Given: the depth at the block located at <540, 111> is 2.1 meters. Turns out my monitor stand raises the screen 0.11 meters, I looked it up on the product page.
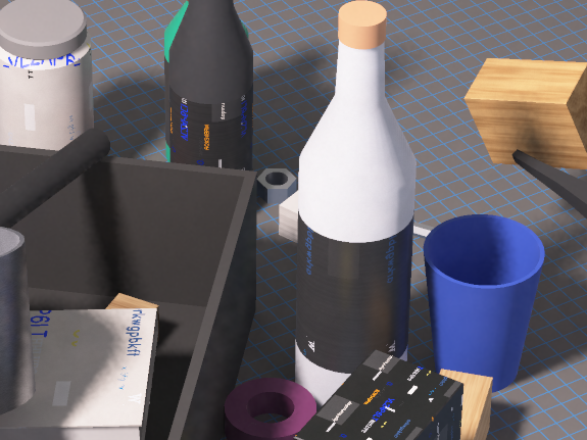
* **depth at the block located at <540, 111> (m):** 2.1
